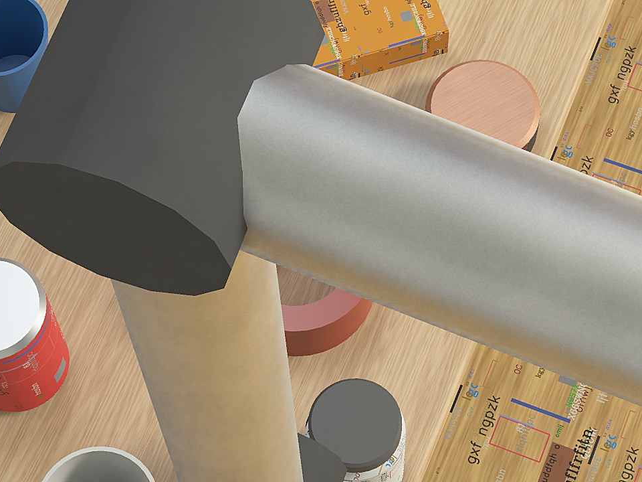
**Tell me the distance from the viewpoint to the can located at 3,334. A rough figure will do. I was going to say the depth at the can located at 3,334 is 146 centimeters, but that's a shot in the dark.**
119 centimeters

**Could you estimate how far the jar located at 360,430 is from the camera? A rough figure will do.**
116 centimeters

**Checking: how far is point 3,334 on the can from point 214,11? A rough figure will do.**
64 centimeters

